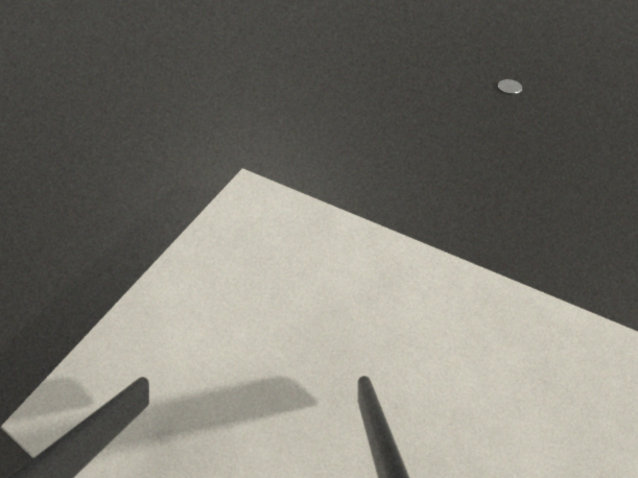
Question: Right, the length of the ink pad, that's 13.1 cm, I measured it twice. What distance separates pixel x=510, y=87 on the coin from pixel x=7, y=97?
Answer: about 42.5 cm

